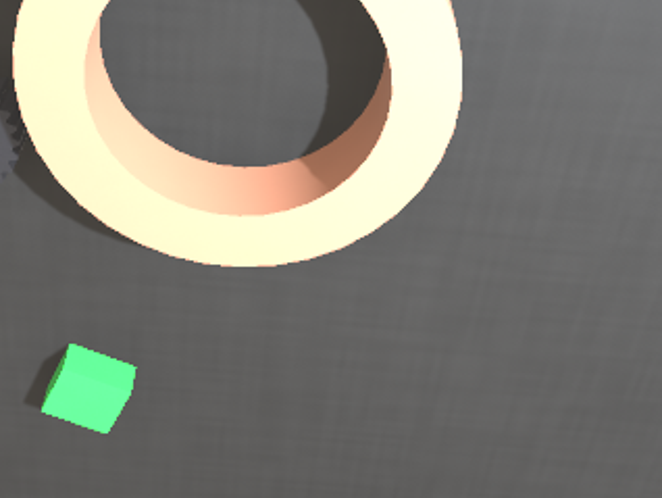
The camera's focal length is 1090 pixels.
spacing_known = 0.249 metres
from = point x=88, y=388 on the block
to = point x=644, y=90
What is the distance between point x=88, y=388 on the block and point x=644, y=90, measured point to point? 0.249 metres
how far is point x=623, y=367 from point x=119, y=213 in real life 0.227 metres
